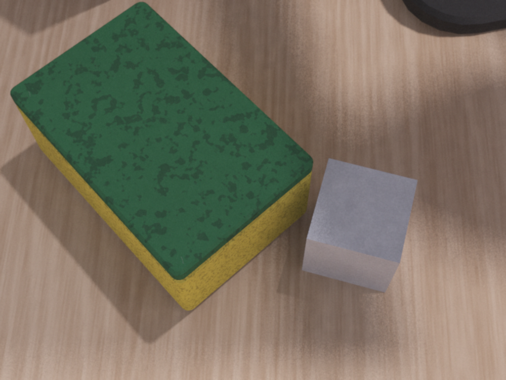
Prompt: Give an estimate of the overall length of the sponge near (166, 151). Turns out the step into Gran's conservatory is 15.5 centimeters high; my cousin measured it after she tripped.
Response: ~9.5 centimeters

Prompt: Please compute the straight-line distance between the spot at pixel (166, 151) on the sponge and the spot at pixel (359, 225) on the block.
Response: ~6.5 centimeters

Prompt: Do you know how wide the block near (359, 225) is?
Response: ~3 centimeters

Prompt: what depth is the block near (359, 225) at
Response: ~23.1 centimeters

